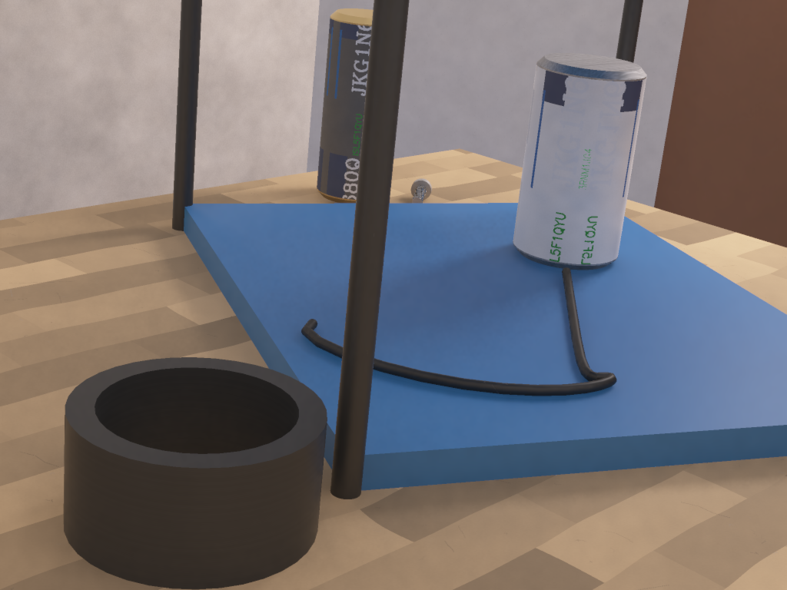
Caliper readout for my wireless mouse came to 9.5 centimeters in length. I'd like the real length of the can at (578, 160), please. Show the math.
Depth ≈ 79.8 cm
Edges: (563, 268), (593, 54)
Span in the image = √((593 - 563)² + (268 - 54)²) = 216 px
Focal length ≈ 1320 px
Actual span = depth × span in the image / focal length = 79.8 × 216 / 1320 = 13.1 cm
